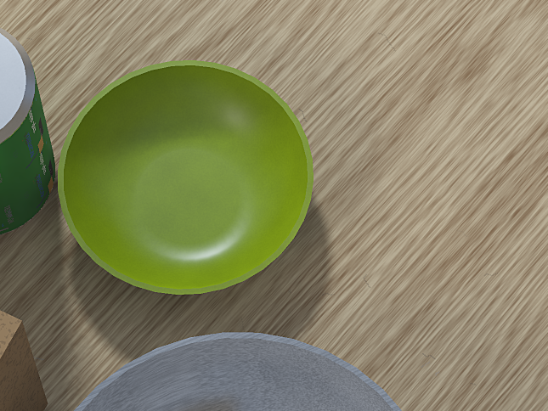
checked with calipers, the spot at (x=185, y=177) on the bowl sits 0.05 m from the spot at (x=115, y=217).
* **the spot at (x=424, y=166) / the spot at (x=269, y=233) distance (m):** 0.11
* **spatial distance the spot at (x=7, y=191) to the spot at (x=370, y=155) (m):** 0.22
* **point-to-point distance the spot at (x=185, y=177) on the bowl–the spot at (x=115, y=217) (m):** 0.05
